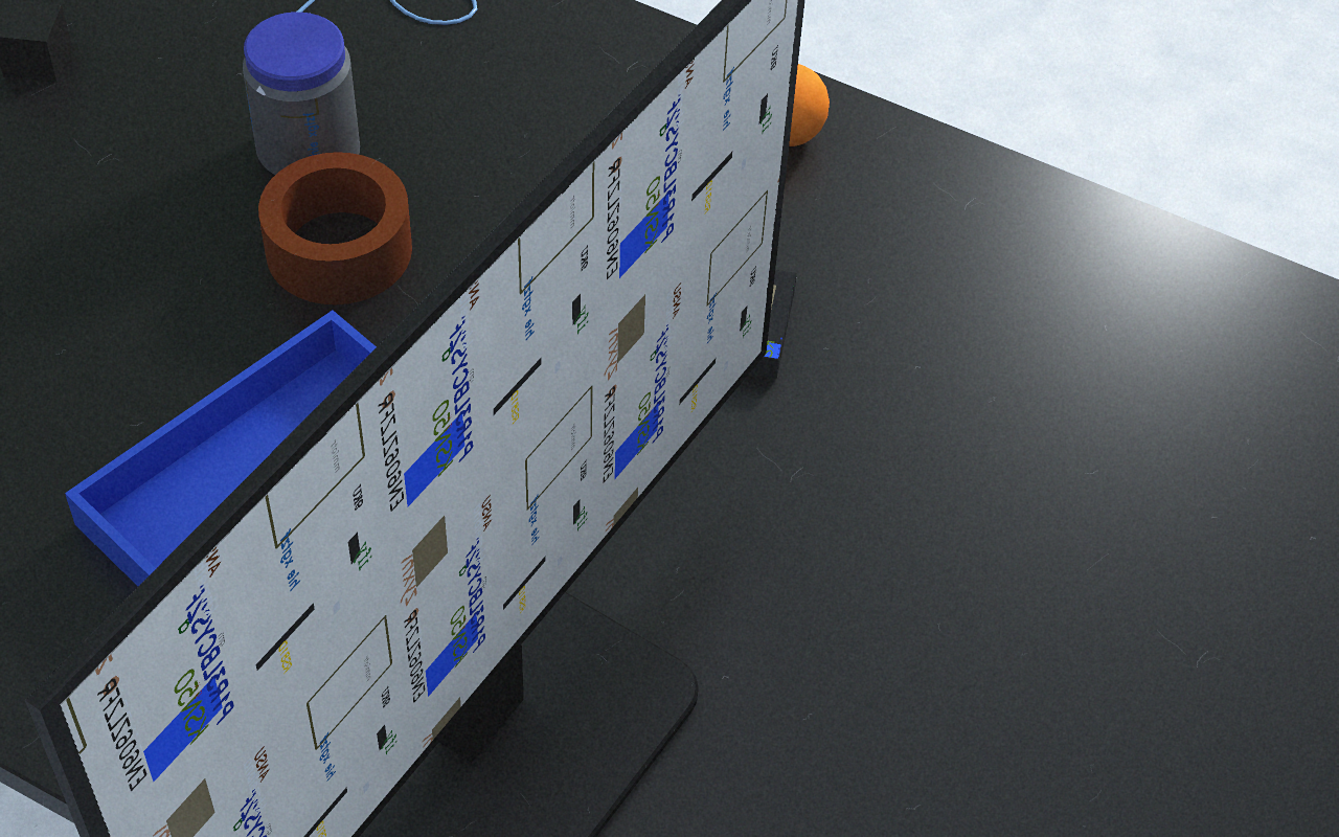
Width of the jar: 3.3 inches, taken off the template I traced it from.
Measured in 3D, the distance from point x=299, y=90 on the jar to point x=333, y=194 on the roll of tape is 3.8 inches.
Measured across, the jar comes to 3.3 inches.
